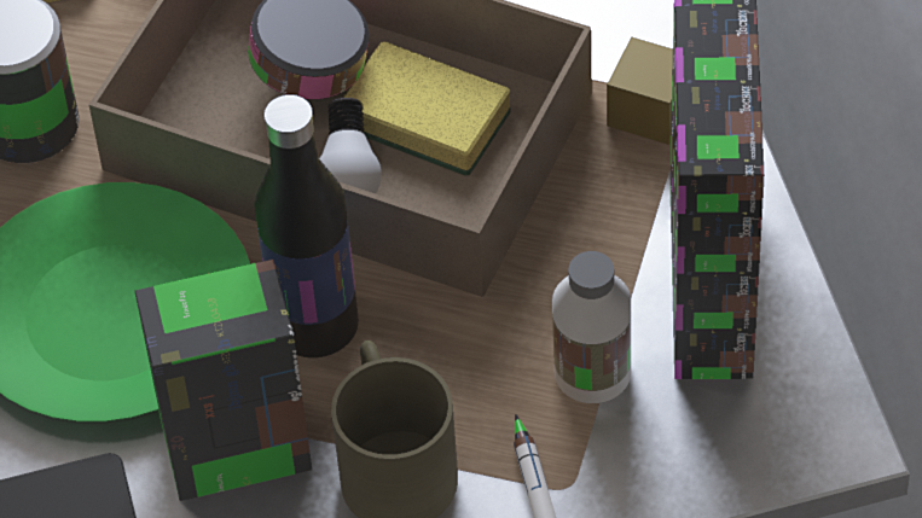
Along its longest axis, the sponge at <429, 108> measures 0.11 m.
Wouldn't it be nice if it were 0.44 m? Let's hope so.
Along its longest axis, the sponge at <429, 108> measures 0.11 m.
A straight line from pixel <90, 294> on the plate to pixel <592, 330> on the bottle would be 0.37 m long.
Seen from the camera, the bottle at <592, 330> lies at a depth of 2.12 m.
